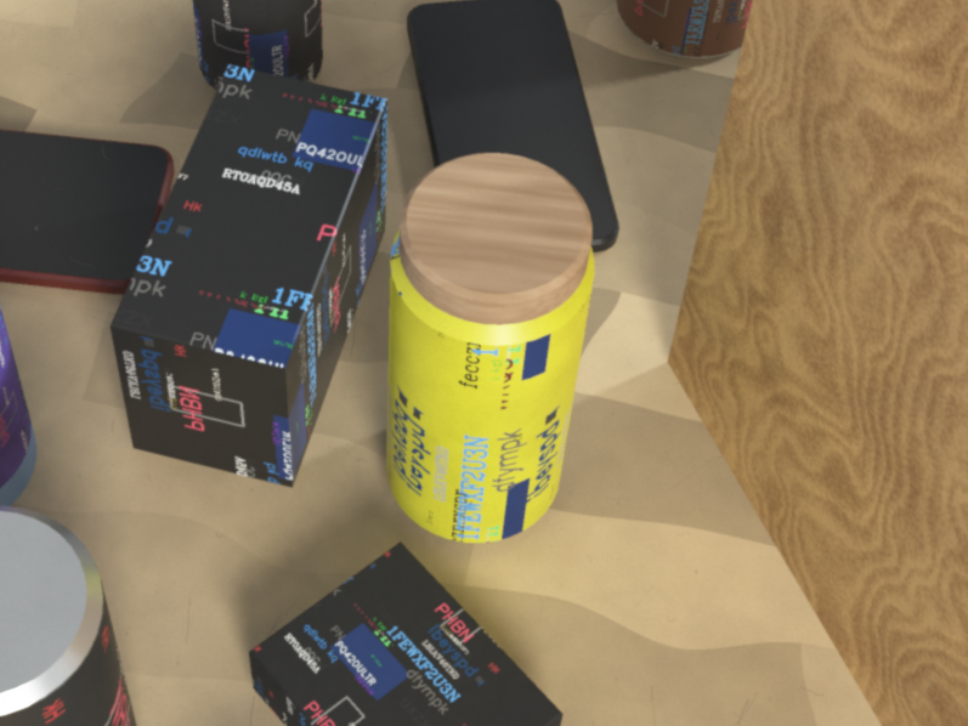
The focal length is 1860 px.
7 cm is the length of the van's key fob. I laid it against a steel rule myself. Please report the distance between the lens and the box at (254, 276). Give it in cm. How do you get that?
Actual size ≈ 14.6 cm
Edges: (182, 459), (317, 84)
Apparent size = √((317 - 182)² + (459 - 84)²) = 399 px
Distance = focal length · actual size / apparent size = 1860 · 14.6 / 399 = 68.1 cm
